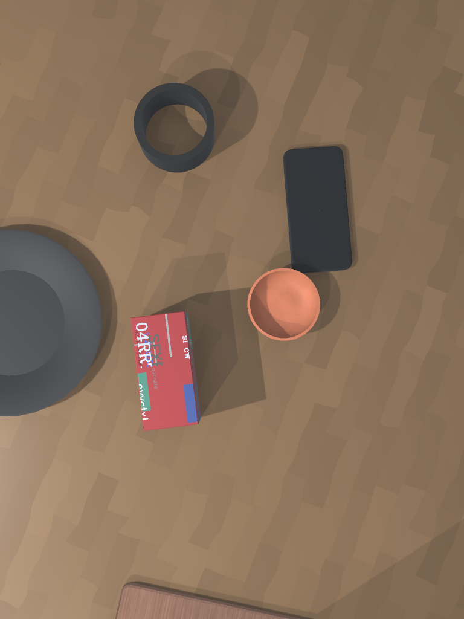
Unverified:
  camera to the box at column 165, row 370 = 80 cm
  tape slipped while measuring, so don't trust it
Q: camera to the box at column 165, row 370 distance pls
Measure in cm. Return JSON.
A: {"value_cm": 75.6}
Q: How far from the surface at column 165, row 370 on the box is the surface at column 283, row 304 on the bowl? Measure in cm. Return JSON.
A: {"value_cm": 16.9}
